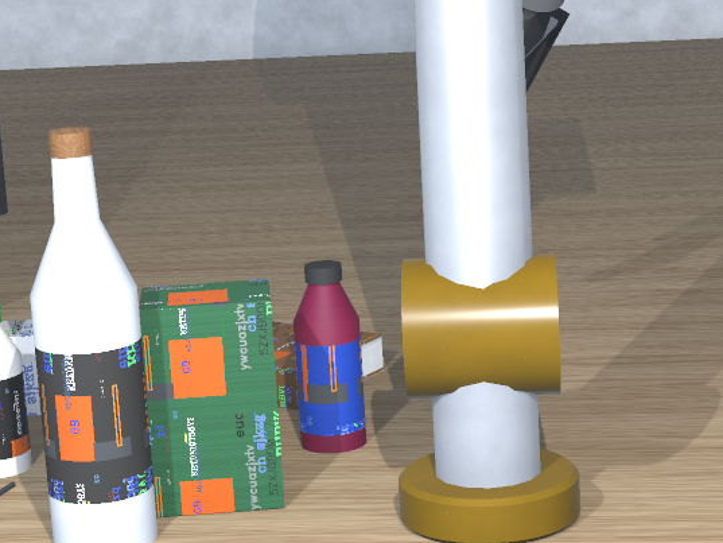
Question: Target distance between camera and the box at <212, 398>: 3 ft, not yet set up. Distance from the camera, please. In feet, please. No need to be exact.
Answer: ~5 ft

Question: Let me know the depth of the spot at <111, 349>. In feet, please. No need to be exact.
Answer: ~5 ft

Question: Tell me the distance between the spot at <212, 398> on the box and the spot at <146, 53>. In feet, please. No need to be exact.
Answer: ~9 ft

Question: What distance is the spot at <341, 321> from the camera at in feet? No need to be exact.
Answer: ~6 ft

